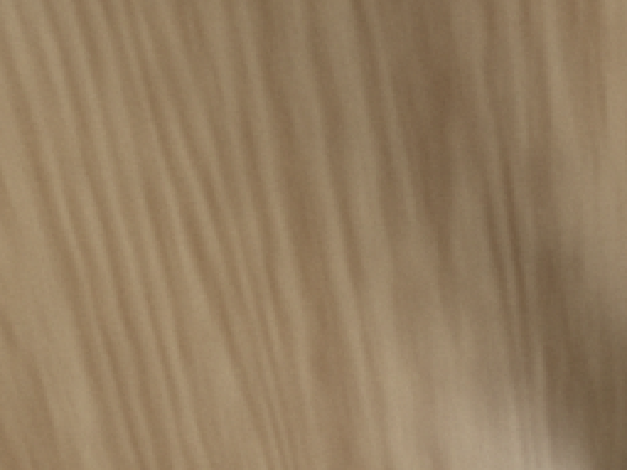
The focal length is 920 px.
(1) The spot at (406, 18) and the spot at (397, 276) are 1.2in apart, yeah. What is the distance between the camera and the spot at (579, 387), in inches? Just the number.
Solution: 4.8
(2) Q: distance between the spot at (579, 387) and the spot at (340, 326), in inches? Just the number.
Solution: 1.3
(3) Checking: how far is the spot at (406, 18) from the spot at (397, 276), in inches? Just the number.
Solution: 1.2
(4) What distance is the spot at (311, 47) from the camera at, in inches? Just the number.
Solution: 4.2
